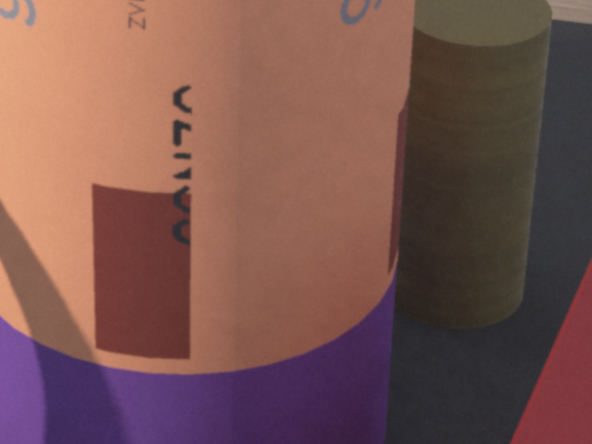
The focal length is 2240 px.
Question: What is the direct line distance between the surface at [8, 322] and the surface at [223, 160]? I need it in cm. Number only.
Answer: 5.6

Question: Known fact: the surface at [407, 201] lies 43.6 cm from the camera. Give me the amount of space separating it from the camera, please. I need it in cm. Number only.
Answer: 43.6

